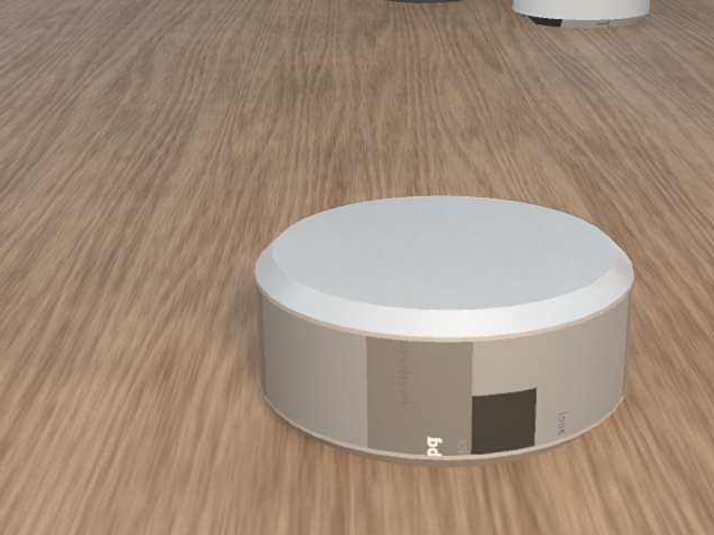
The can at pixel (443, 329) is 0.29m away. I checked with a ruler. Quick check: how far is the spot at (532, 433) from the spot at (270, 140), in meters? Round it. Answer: 0.34m
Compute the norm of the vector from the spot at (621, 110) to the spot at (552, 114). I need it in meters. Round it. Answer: 0.04m
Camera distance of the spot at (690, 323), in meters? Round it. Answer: 0.39m
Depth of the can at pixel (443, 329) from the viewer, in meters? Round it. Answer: 0.29m
